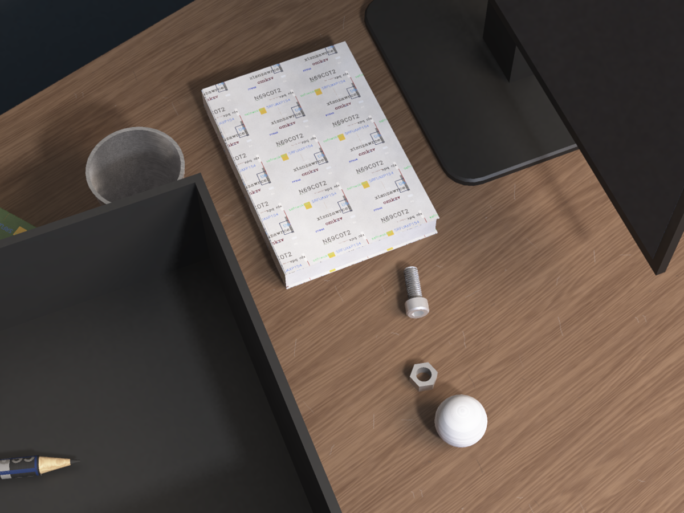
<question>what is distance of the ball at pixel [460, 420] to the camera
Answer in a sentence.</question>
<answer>That's 0.947 m.</answer>
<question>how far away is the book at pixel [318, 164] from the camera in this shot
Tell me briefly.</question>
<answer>Roughly 1.074 m from the viewpoint.</answer>
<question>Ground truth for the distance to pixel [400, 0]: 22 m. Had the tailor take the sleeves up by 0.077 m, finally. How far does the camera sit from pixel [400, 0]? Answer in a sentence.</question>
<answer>That 22 m doesn't fit this picture. I'd estimate 1.179 m.</answer>
